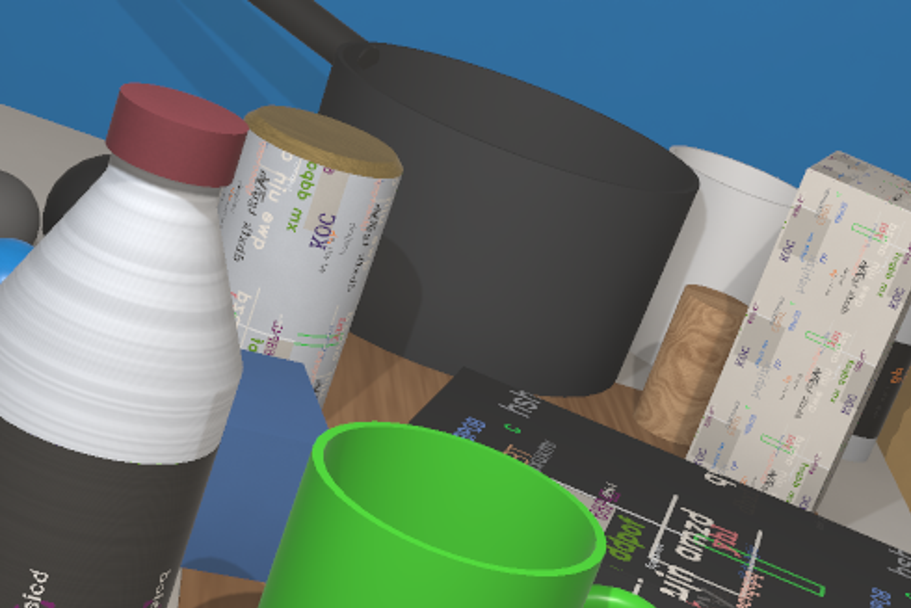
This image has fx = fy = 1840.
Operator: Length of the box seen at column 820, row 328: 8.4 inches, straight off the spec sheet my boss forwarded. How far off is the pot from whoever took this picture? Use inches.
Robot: about 45.7 inches
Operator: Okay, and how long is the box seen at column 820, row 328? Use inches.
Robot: 8.4 inches
